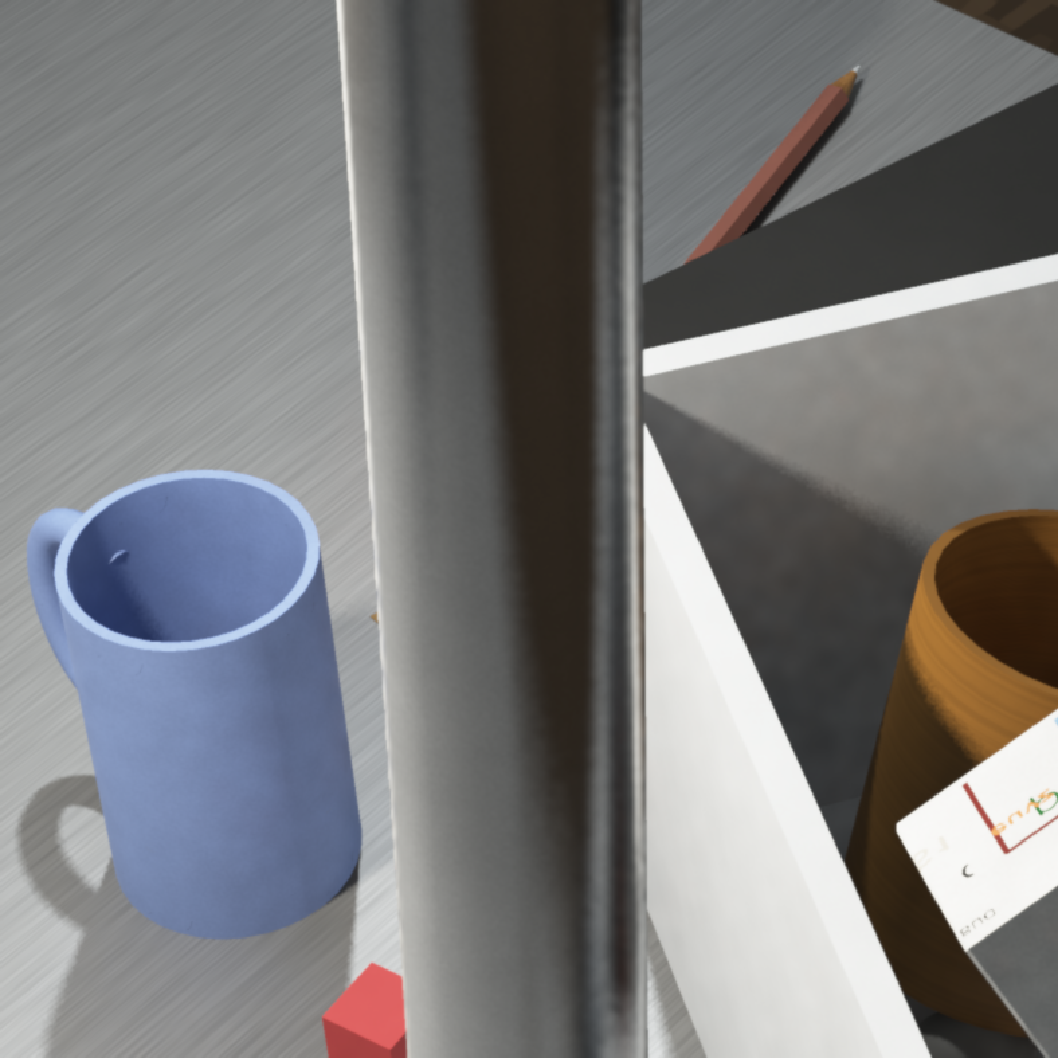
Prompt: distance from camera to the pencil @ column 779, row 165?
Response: Around 136 cm.

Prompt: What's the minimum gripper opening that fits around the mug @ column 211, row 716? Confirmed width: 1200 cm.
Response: Roughly 7 cm. The 1200 cm figure must have the wrong number or unit.

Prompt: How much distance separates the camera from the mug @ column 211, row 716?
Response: Around 108 cm.

